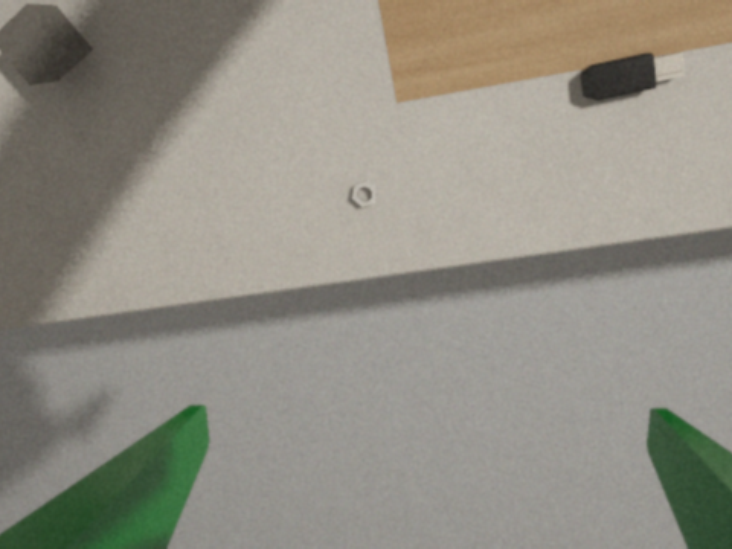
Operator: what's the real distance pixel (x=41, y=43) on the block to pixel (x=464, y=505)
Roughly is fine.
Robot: ~114cm
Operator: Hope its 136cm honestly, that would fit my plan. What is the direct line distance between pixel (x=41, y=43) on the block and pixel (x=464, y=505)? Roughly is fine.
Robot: ~114cm
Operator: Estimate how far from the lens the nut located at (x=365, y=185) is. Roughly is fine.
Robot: ~40cm
